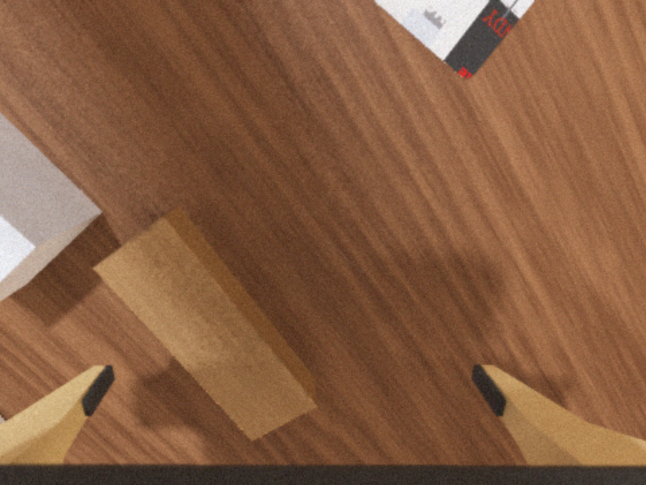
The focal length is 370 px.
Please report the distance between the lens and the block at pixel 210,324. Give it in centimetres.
13.1
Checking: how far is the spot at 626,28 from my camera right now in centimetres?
13.1
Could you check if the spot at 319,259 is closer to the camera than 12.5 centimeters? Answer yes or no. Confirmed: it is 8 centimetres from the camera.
Yes.
